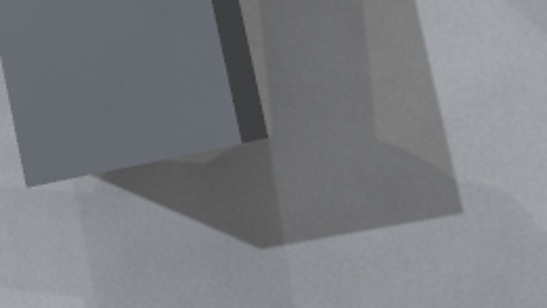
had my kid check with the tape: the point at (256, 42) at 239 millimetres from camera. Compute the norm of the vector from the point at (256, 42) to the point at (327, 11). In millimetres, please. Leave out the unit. 19
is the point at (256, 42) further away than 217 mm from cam Yes.
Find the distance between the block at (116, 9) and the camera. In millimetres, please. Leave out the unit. 197
